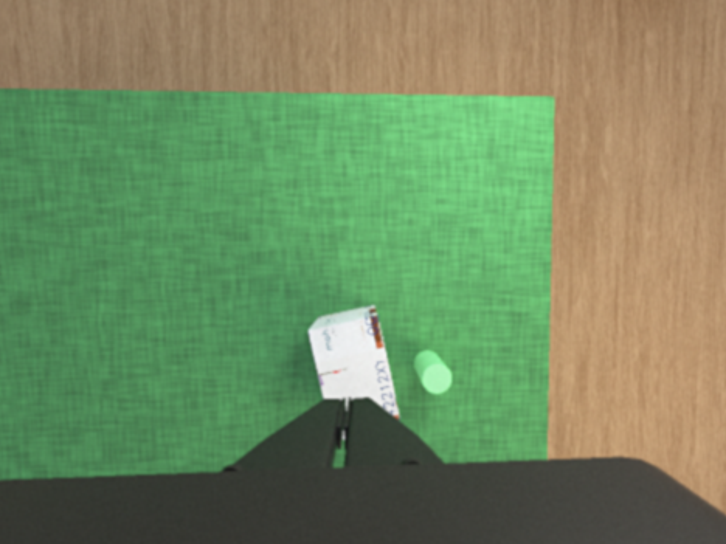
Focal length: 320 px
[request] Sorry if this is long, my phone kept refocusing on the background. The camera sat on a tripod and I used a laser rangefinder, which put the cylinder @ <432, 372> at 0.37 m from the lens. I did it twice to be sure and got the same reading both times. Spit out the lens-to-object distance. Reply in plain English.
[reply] The distance from the camera to the cylinder @ <432, 372> is 0.37 m.
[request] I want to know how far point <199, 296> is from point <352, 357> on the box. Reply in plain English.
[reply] The vector from point <352, 357> on the box to point <199, 296> has a length of 0.23 m.
